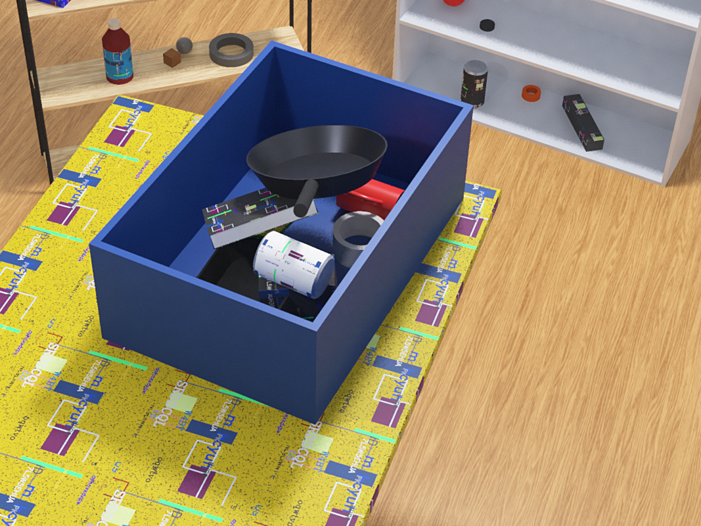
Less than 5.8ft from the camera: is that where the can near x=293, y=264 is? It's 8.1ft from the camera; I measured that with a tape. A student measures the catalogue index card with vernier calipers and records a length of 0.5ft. No.
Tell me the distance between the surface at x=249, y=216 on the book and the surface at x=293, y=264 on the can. 0.6ft.
